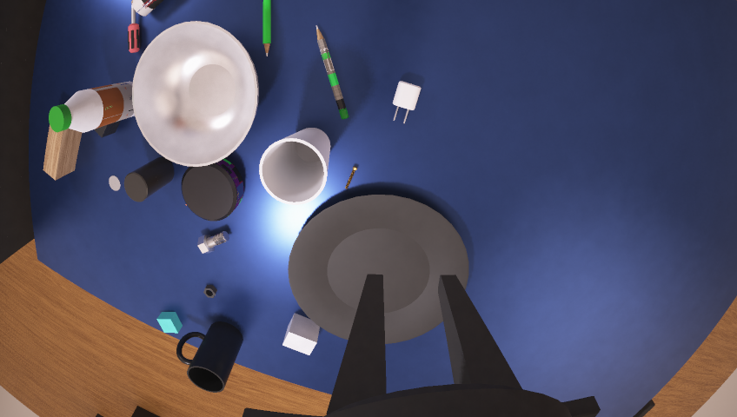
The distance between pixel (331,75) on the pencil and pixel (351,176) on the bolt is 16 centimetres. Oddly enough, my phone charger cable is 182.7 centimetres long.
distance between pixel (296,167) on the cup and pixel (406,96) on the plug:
18.9 centimetres
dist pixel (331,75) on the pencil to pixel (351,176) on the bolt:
16 centimetres
